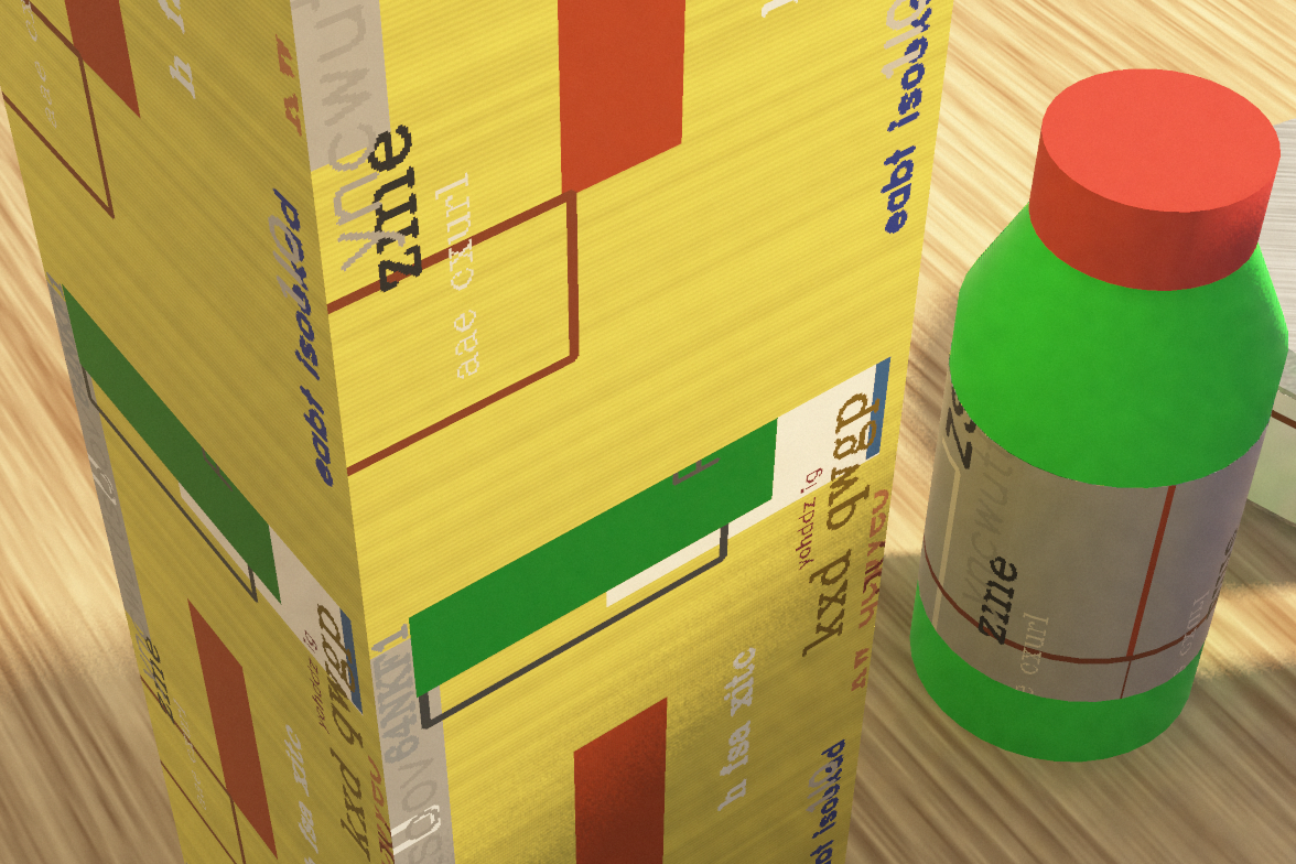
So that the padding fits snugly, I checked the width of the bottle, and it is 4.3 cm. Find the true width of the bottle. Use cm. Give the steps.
Real size ≈ 4.3 cm (as stated)
There's nothing to calculate: the width is 4.3 cm.
